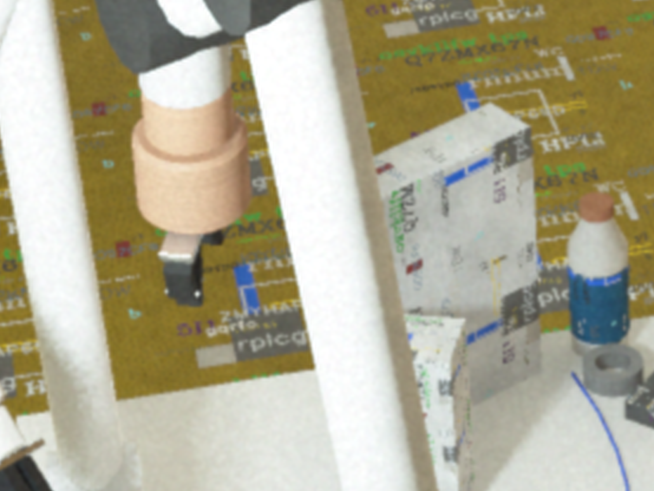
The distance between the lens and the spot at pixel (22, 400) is 3.61m.
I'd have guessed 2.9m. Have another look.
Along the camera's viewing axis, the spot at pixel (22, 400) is 3.61m out.
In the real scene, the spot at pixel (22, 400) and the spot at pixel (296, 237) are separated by 1.89m, point to point.
